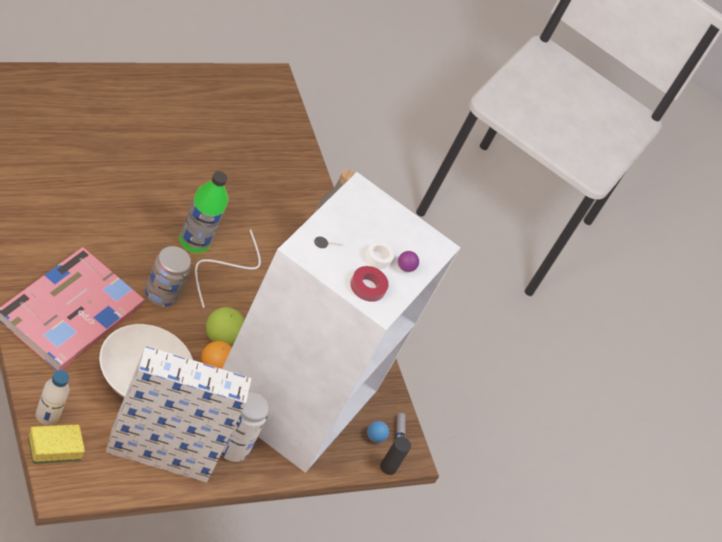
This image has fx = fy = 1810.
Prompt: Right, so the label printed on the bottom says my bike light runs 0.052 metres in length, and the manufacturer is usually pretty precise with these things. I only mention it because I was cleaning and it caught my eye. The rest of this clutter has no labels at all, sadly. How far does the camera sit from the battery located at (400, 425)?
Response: 3.65 metres

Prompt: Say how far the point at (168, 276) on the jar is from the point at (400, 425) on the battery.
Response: 0.55 metres

